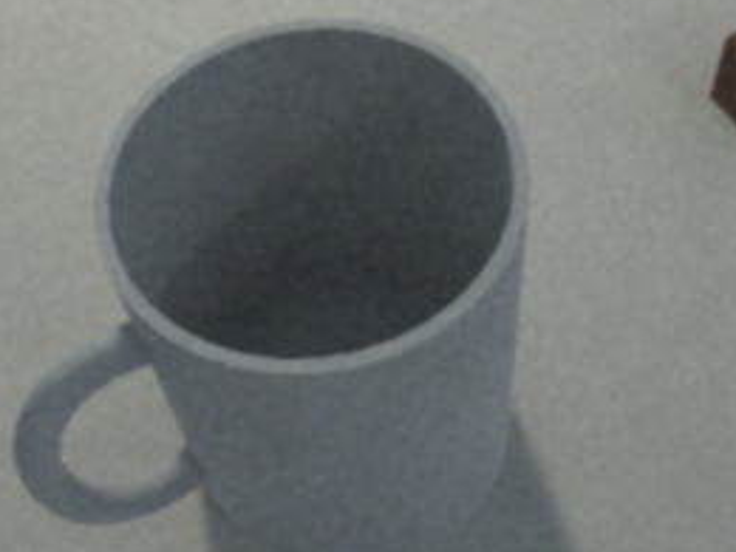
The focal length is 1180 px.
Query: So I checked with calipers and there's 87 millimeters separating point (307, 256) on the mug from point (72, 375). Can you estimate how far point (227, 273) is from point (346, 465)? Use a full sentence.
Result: The vector from point (346, 465) to point (227, 273) has a length of 67 millimeters.
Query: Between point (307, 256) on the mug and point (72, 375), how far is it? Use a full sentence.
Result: A string stretched from point (307, 256) on the mug to point (72, 375) would measure 87 millimeters.
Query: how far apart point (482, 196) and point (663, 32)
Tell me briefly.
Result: As the crow flies, point (482, 196) to point (663, 32) is 122 millimeters.
